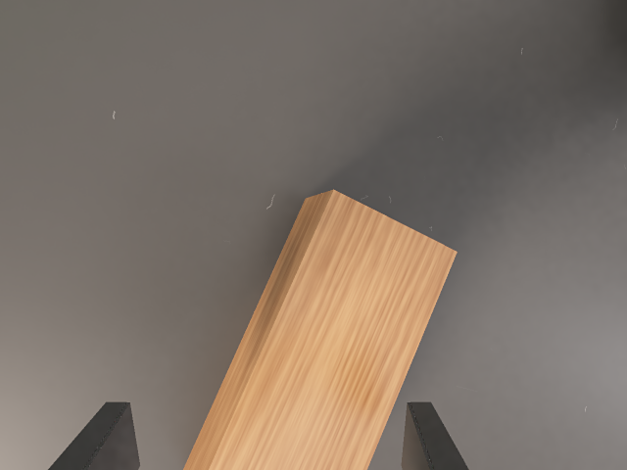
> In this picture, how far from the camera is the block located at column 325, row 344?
0.107 m.
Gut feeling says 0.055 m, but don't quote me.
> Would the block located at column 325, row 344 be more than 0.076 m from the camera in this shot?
Yes.
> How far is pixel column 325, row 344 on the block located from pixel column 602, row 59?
0.183 m.
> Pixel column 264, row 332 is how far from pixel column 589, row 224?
0.158 m.
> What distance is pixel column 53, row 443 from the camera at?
0.124 m.
